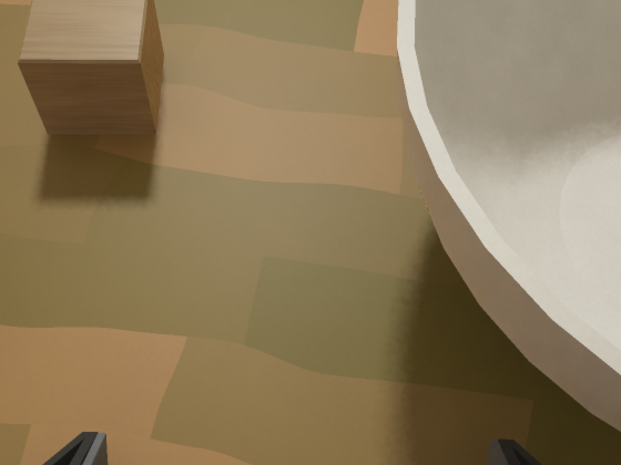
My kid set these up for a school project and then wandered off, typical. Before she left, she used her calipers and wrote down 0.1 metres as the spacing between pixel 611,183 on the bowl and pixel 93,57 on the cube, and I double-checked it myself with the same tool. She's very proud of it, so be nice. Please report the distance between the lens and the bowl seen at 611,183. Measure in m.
0.15 metres
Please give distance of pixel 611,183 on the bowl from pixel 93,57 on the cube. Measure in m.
0.1 metres
